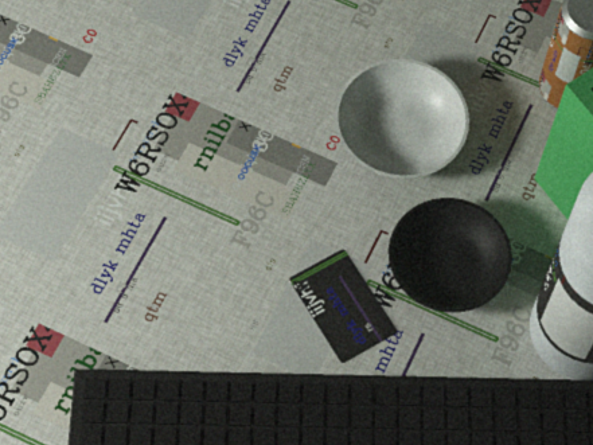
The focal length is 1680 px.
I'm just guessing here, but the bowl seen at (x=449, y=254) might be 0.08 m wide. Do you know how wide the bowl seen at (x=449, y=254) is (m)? Maybe 0.1 meters.
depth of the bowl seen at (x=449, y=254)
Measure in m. I'd say 1.4 meters.
